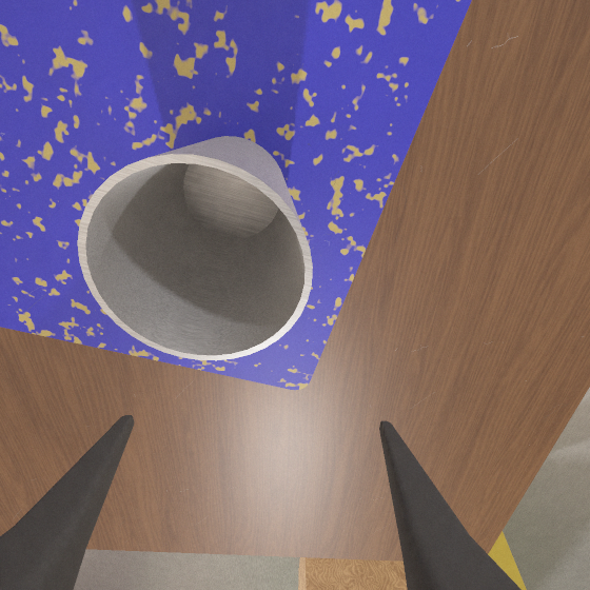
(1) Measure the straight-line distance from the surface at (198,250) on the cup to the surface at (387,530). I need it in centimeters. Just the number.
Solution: 38.7
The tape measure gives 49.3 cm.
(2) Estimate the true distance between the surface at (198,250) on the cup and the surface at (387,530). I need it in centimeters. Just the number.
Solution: 49.3
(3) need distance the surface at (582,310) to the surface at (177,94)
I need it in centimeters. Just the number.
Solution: 38.1
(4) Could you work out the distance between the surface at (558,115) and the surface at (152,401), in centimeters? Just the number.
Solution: 44
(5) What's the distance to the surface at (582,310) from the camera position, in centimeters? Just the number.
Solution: 36.4
